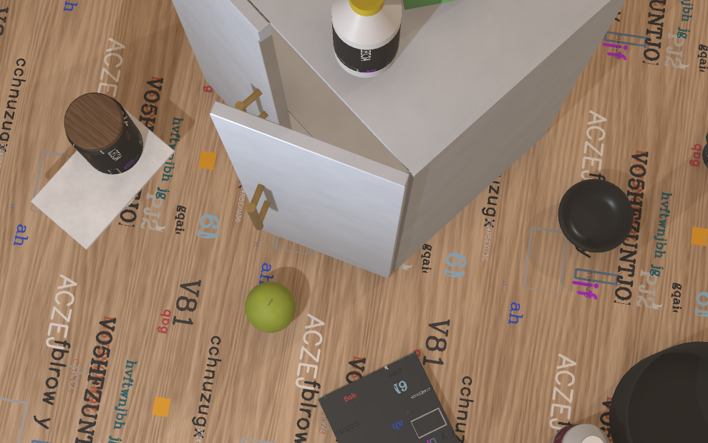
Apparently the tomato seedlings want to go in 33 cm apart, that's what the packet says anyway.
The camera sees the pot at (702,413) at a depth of 160.5 cm.
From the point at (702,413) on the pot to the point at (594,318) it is 19.4 cm.
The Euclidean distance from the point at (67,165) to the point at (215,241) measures 22.9 cm.
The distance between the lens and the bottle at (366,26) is 97.2 cm.
